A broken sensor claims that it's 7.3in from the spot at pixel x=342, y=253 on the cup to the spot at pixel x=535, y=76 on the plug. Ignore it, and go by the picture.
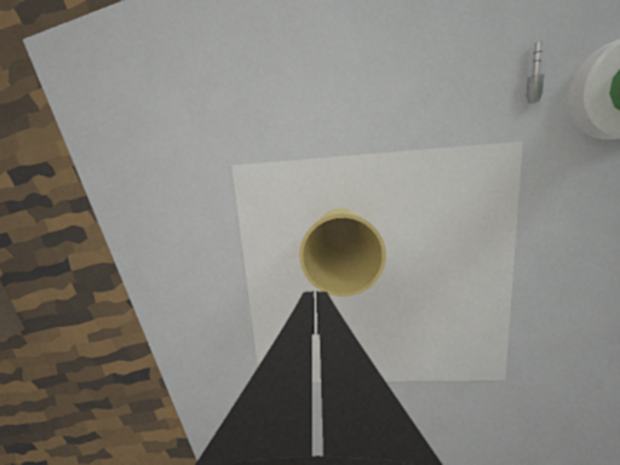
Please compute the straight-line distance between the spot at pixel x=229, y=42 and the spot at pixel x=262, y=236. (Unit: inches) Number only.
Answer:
8.1
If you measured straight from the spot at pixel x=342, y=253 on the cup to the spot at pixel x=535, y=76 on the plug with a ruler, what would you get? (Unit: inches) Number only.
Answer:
9.8
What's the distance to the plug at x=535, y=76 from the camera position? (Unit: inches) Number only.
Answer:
11
